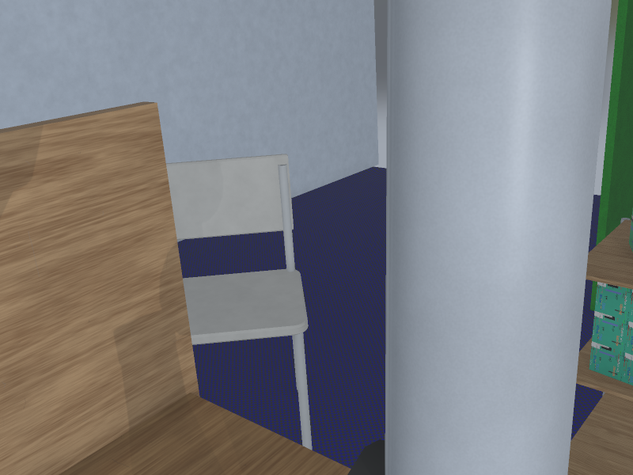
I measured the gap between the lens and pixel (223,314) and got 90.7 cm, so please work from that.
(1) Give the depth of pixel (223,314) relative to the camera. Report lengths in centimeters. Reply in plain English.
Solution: The depth is 90.7 centimeters.
